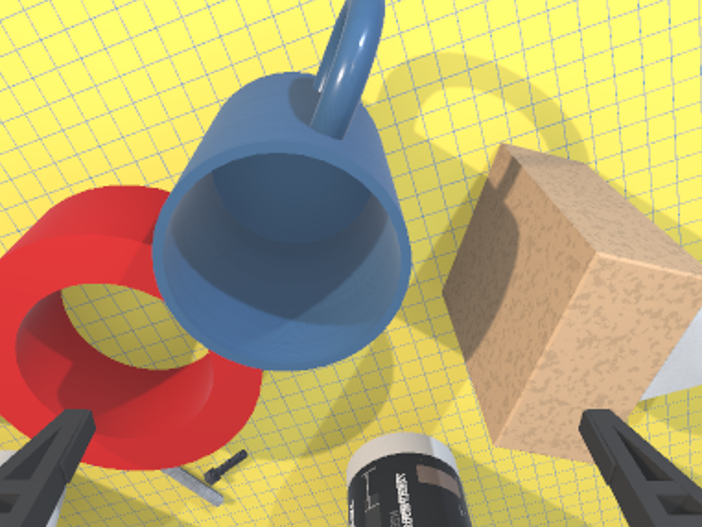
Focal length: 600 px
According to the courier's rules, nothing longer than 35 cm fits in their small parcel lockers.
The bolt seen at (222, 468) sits 32 cm from the camera.
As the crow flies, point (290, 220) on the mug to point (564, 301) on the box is 12 cm.
